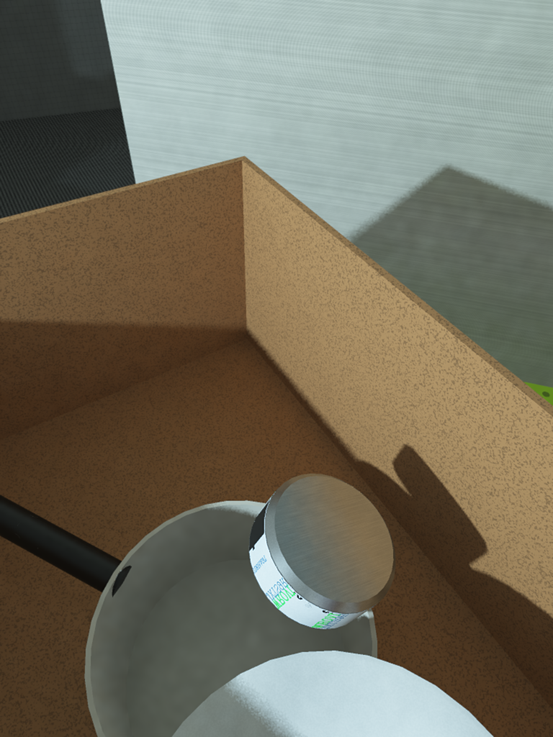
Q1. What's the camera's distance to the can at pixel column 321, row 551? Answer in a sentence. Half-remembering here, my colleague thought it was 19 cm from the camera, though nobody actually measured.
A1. The camera is 28.7 cm from the can at pixel column 321, row 551.

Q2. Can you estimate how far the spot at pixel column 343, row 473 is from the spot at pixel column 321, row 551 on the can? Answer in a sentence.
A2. That's roughly 20.2 cm.

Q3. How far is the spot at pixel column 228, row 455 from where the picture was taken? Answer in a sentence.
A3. It's roughly 49.5 cm from the lens.

